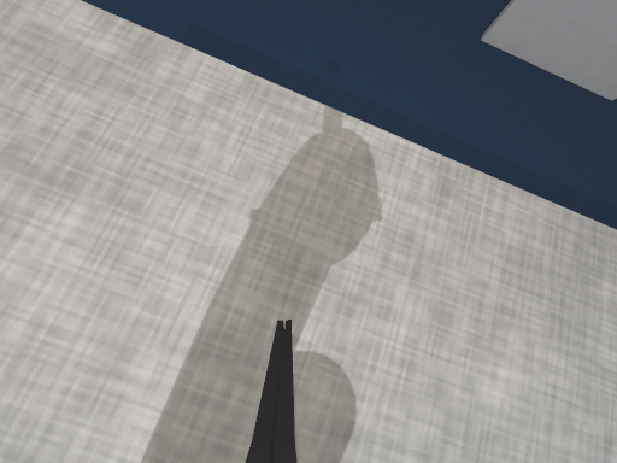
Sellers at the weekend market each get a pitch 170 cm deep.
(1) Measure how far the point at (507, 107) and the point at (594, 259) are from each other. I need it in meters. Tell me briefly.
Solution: Around 1.539 m, point to point.
